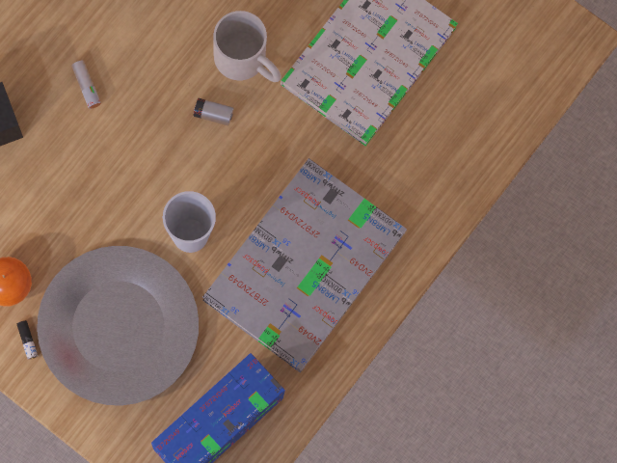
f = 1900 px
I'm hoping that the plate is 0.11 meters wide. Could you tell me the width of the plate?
0.21 meters
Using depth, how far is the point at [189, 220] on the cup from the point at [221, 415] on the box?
0.29 meters
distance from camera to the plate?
2.52 meters
